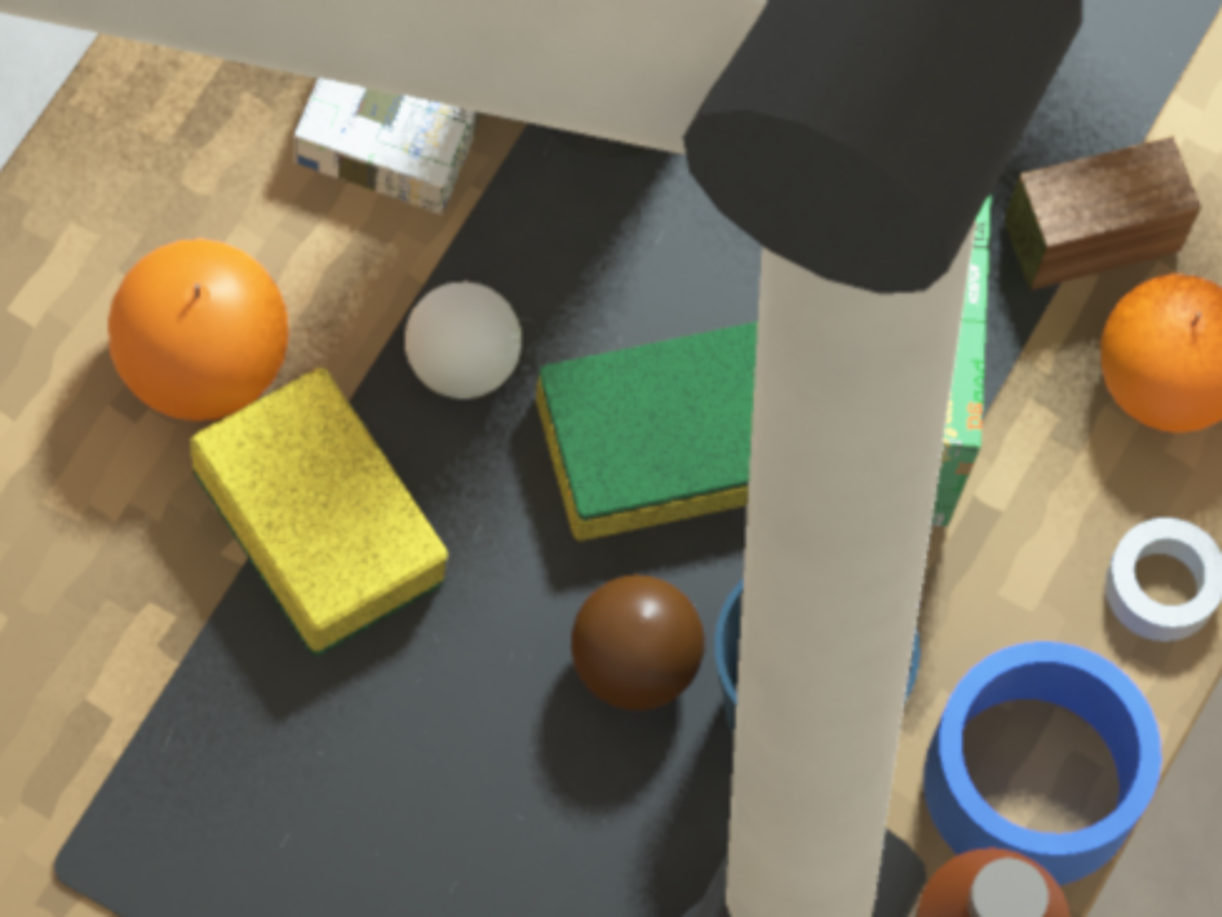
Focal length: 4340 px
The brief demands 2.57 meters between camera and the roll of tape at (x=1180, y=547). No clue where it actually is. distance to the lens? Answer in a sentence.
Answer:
Measured from the camera, the roll of tape at (x=1180, y=547) is 1.89 meters away.
